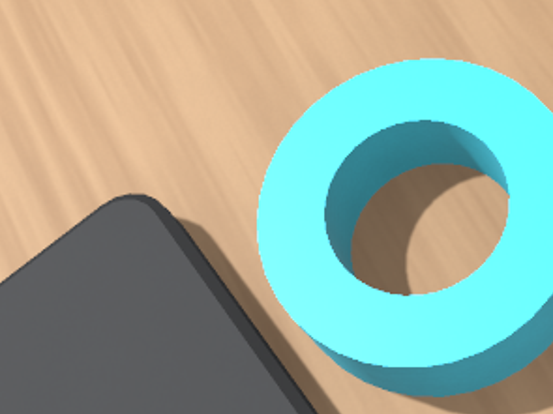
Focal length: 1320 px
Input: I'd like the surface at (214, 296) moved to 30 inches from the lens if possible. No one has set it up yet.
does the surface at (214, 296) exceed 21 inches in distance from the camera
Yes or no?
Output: No
